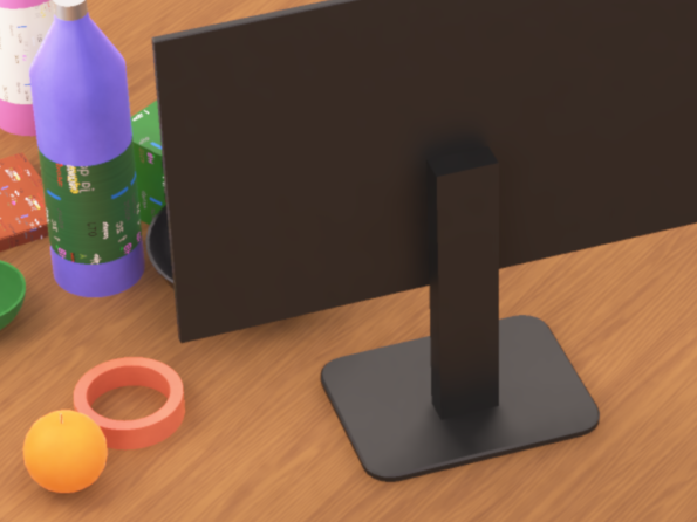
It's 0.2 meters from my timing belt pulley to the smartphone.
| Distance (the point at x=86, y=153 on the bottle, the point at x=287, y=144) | 0.3 meters |
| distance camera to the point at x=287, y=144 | 2.4 meters |
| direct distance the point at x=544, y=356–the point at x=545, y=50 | 0.4 meters |
